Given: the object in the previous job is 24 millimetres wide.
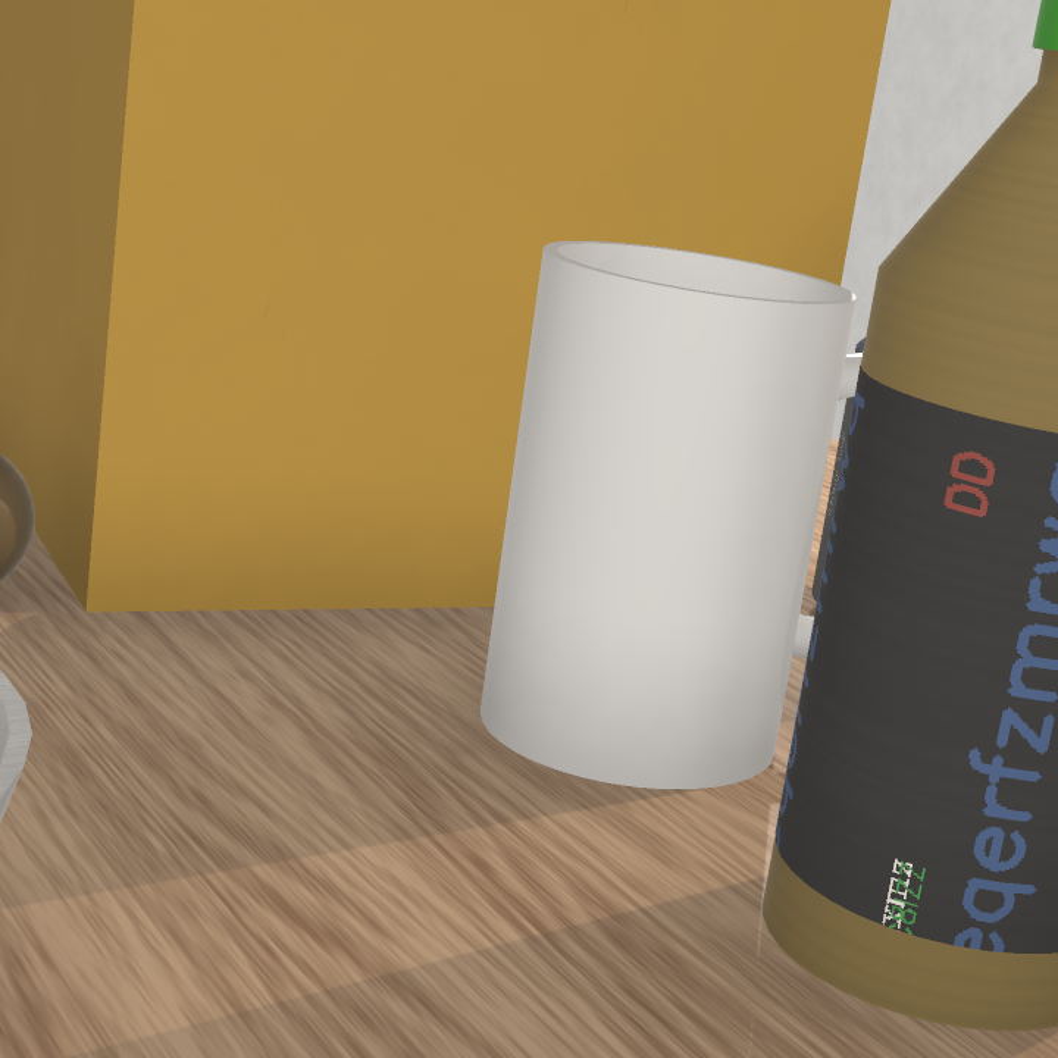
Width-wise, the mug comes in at 66 millimetres.
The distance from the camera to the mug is 393 millimetres.
